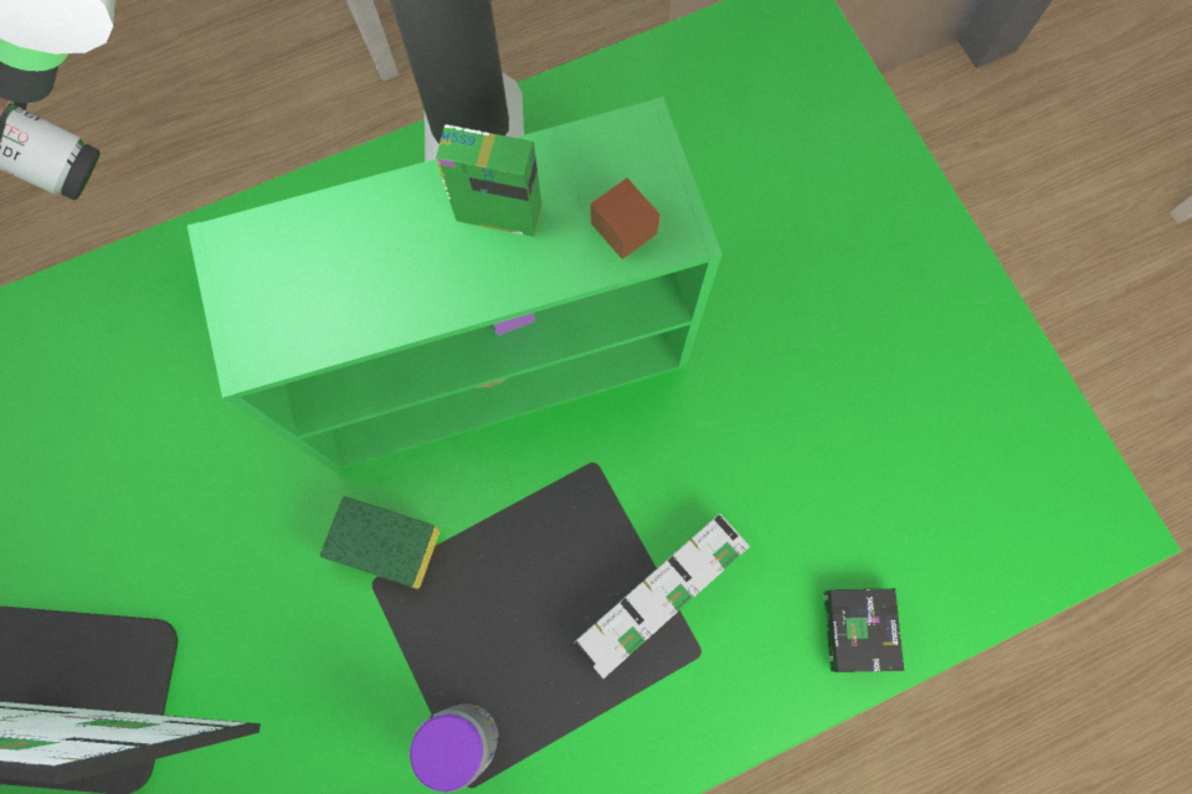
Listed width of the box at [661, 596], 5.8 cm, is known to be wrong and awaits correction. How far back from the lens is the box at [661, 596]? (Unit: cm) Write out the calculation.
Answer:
True size ≈ 4.4 cm
Edges: (646, 579), (676, 612)
Size in the image = sqrt((676 - 646)^2 + (612 - 579)^2) = 45 px
Focal length ≈ 900 px
Distance = focal length * true size / size in the image = 900 * 4.4 / 45 = 88.0 cm
